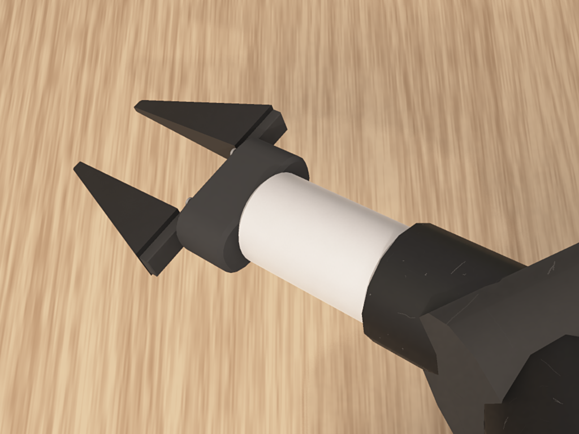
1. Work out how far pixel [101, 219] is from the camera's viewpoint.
About 578 mm from the camera.
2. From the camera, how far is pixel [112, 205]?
About 417 mm from the camera.
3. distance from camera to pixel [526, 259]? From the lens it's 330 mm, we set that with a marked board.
It's 330 mm away.
